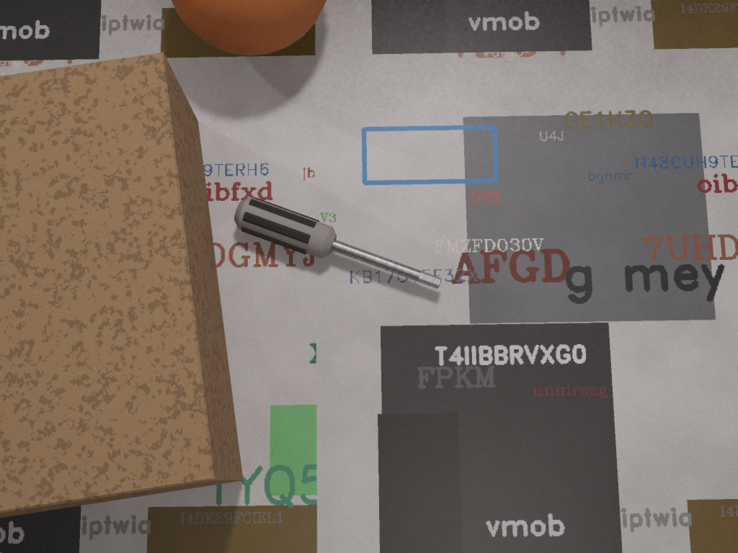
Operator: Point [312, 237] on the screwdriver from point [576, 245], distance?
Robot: 12.3 cm
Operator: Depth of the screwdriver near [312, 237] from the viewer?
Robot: 46.5 cm
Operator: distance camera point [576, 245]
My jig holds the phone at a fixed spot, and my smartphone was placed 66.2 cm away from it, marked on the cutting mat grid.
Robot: 47.9 cm
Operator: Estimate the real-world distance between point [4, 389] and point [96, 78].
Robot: 12.7 cm
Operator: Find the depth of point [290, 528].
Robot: 45.5 cm
